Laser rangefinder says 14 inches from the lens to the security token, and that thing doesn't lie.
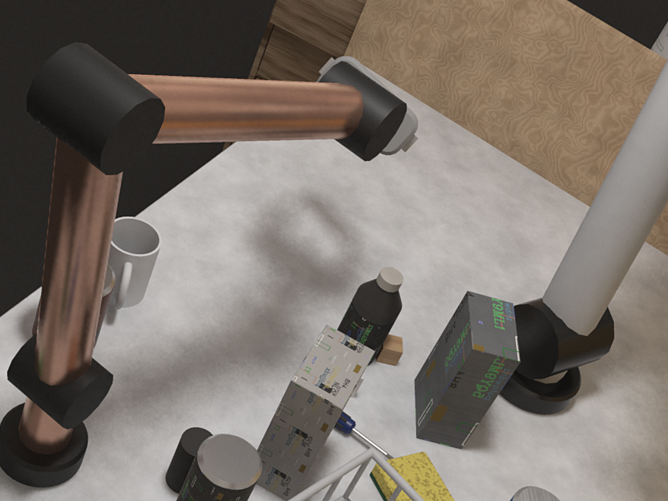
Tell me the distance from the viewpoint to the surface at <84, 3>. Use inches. 116.8 inches.
